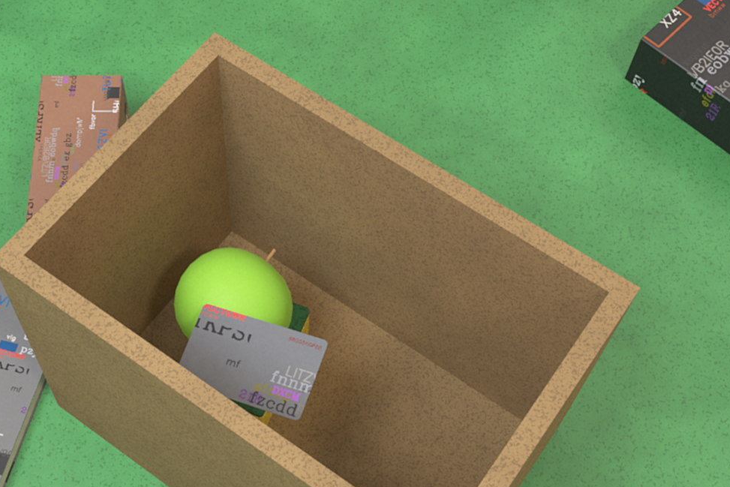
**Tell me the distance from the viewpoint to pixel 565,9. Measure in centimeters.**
103.9

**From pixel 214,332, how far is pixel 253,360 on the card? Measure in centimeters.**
3.3

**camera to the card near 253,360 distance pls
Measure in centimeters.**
72.9

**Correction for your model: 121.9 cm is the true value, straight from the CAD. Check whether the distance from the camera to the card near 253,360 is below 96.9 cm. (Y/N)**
N.

